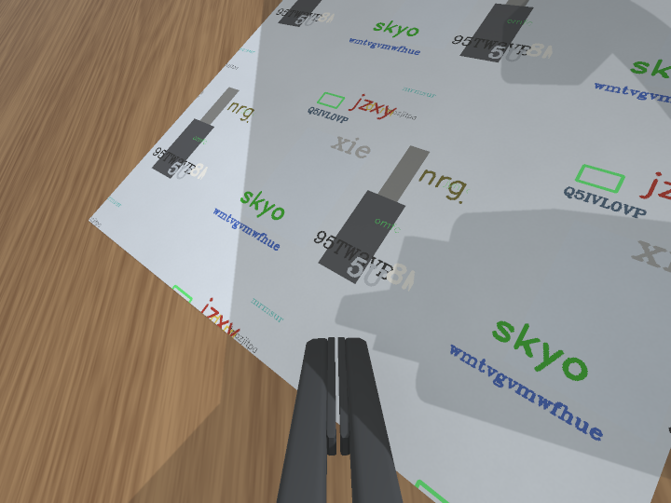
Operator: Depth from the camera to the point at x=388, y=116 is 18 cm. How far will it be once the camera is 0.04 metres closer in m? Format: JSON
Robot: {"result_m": 0.14}
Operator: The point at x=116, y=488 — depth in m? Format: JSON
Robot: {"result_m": 0.138}
